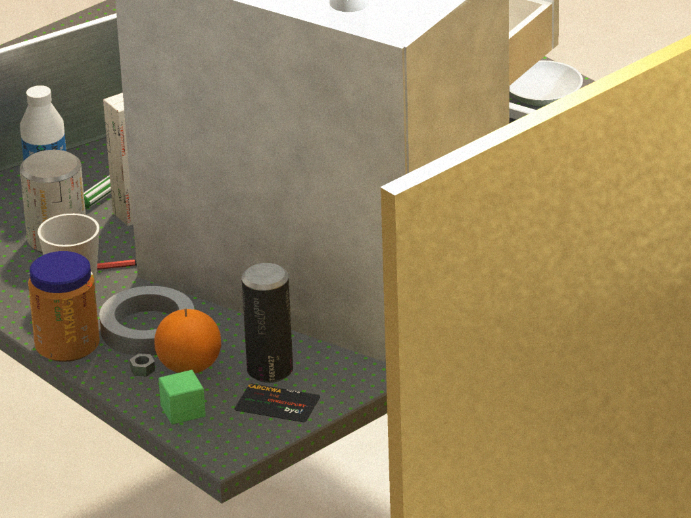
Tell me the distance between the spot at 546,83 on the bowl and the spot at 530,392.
~100 cm

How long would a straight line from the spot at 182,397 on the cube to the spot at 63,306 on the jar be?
~19 cm

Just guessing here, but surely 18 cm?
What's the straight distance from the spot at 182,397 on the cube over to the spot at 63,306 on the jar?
~19 cm

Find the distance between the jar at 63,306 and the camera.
~354 cm

